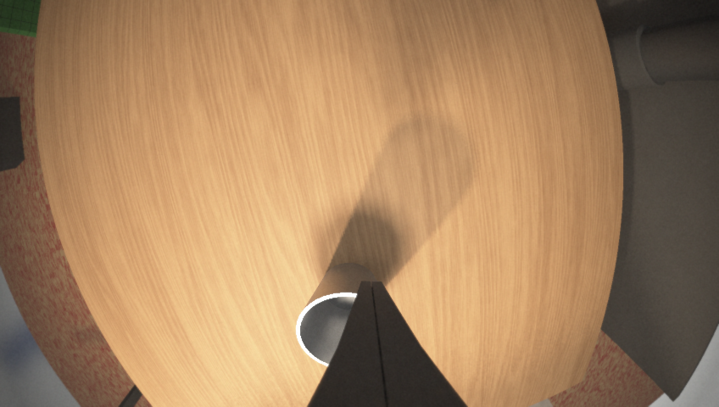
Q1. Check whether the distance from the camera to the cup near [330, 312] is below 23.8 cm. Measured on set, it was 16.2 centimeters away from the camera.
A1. Yes

